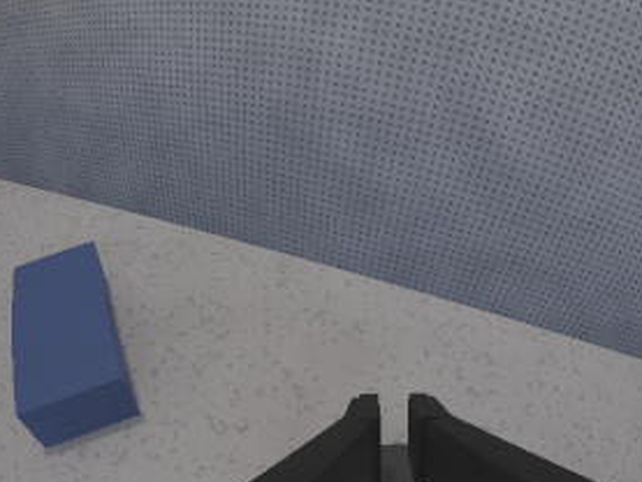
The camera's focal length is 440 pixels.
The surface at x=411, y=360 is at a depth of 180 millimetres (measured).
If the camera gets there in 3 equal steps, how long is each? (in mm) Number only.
60
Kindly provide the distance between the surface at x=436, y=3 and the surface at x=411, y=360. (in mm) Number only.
216
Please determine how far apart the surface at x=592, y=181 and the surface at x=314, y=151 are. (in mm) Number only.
209
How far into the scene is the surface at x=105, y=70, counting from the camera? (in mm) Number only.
355
